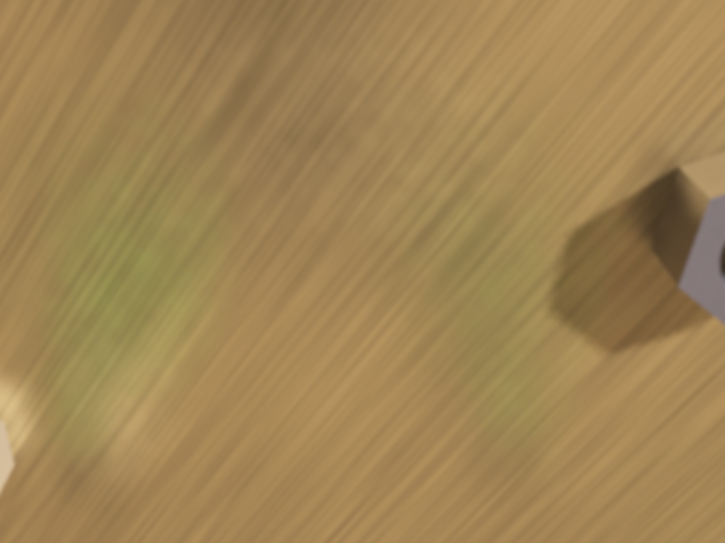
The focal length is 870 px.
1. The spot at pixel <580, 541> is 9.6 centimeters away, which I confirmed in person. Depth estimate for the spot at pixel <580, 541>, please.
9.6 centimeters
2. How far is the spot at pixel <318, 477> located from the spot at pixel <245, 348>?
Around 1.7 centimeters
